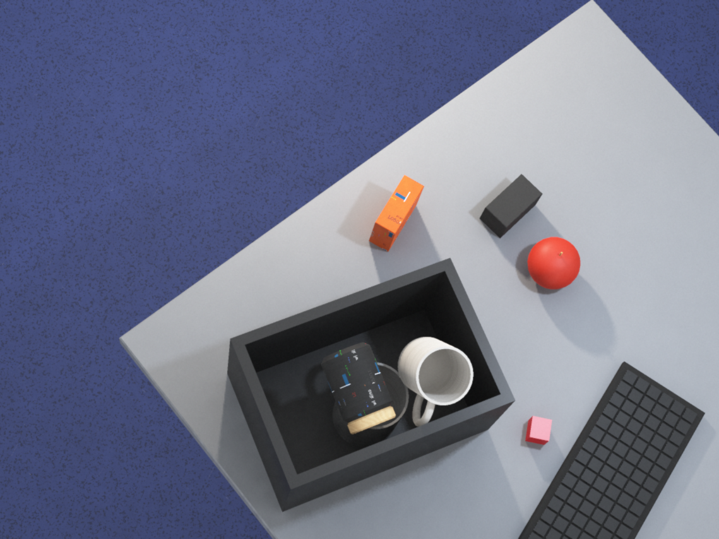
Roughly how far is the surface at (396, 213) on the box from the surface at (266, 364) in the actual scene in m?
roughly 0.27m
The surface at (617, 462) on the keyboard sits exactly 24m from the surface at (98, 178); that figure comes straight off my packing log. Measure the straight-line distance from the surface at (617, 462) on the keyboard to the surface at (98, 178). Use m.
24m can't be right. It looks like about 1.2m.
